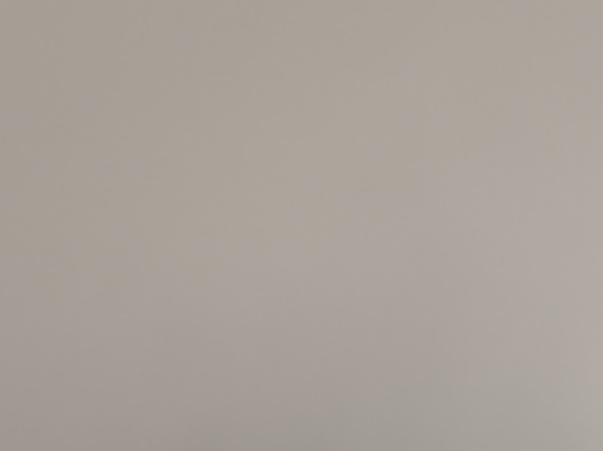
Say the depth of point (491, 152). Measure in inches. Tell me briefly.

Depth: 6.3 inches.

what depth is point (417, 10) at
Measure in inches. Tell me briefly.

Maybe 6.2 inches.

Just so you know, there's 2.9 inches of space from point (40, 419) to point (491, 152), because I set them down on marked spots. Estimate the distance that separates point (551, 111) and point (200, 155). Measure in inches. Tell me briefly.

Straight line: 1.9 inches.

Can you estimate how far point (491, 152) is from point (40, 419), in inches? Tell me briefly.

It comes to 2.9 inches.

